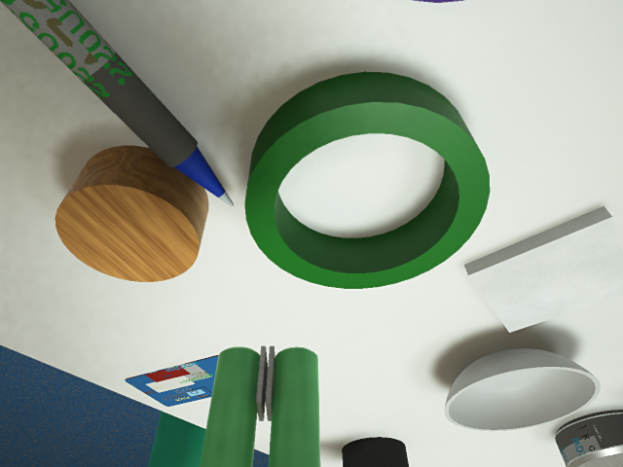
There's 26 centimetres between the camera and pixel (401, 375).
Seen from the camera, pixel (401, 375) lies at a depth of 26 centimetres.
